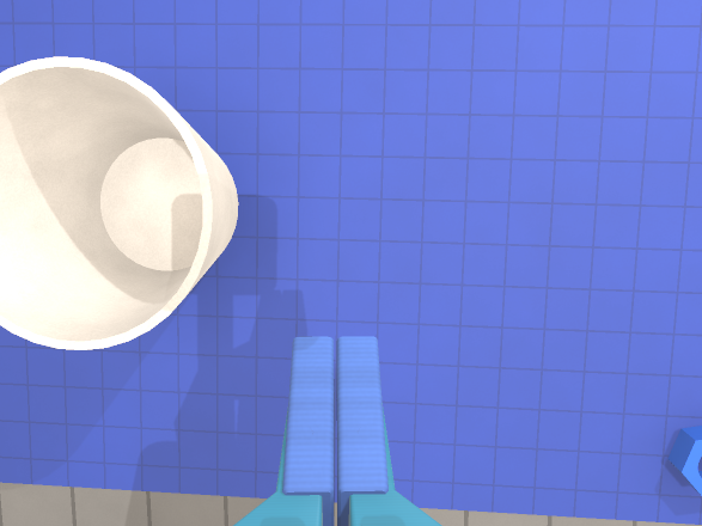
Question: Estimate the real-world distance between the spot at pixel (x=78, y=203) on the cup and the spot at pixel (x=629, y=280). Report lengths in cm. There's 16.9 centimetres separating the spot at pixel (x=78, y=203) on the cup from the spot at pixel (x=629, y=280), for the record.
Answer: 16.9 centimetres

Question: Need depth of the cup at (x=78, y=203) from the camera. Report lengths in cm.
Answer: 18.3 centimetres

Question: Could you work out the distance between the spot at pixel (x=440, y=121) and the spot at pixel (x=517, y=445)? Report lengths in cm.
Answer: 10.5 centimetres

